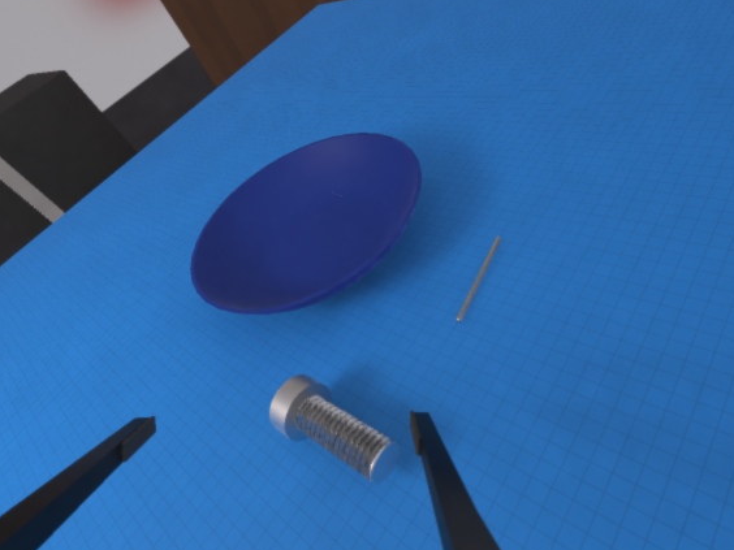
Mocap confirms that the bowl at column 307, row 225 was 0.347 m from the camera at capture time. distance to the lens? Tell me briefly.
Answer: 0.347 m from the camera.
